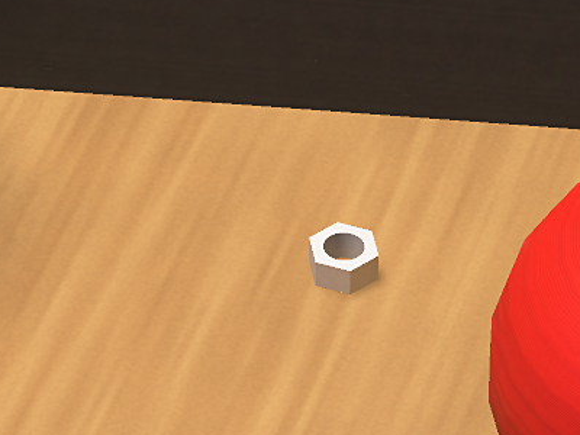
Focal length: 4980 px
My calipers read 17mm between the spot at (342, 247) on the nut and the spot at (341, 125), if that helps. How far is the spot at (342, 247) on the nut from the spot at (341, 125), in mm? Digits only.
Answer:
17
